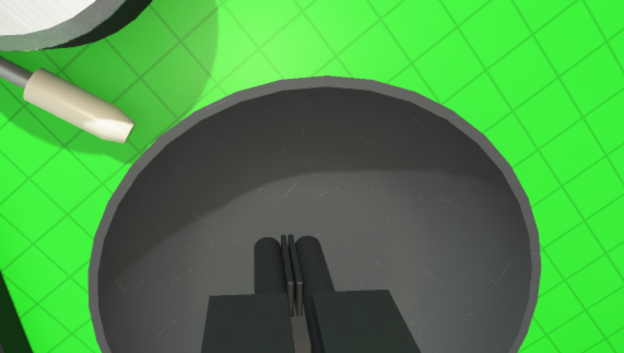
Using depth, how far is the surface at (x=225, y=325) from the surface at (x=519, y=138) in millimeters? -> Somewhere around 128 mm.
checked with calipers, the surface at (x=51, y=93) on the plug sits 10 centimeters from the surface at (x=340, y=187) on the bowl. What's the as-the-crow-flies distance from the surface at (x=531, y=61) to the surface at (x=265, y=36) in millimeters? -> It comes to 91 mm.
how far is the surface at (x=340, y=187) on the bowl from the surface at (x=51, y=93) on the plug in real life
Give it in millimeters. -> I get 100 mm.
